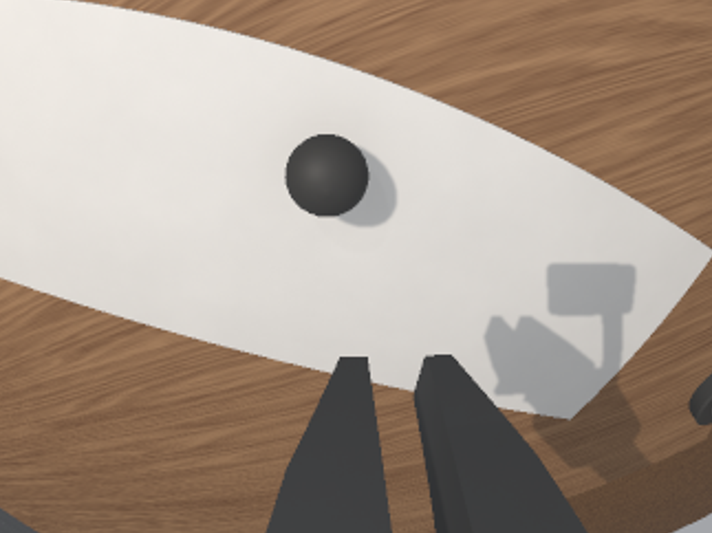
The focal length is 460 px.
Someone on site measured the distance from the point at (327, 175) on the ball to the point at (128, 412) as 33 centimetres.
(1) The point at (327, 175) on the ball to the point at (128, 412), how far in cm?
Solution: 33 centimetres
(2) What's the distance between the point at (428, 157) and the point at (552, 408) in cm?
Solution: I get 29.6 centimetres.
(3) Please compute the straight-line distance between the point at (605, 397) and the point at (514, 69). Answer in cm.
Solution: Straight line: 34.9 centimetres.
